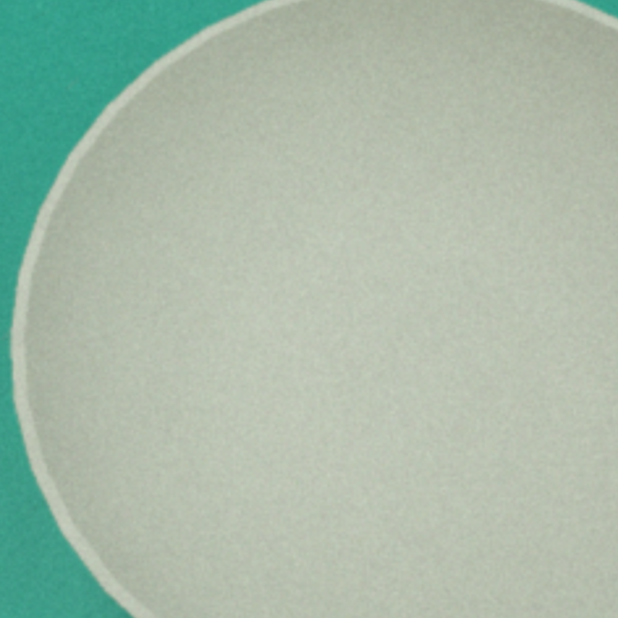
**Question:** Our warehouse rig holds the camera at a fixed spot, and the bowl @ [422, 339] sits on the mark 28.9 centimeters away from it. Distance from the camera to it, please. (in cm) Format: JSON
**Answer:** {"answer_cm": 28.9}

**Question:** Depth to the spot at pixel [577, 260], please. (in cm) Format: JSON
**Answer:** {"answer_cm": 28.8}

